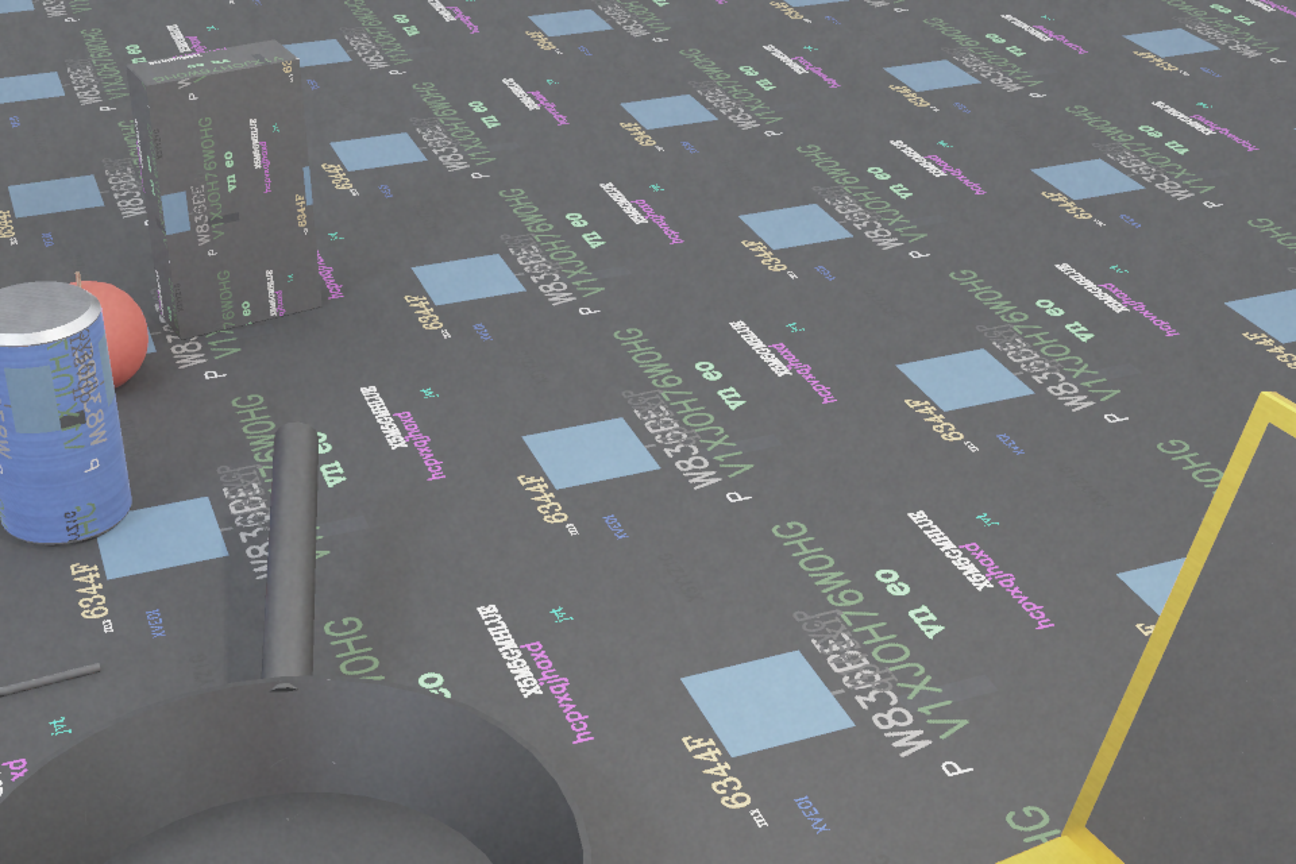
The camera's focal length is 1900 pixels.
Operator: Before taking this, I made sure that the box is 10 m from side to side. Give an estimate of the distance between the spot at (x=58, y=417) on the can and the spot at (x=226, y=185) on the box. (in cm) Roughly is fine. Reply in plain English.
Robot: They're about 25 centimeters apart.
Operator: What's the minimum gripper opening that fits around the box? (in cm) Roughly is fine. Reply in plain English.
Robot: I think there's been a mix-up: it looks like 10 centimeters, not 10 m.
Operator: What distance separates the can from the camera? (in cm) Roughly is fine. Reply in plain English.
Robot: The depth is 93 centimeters.
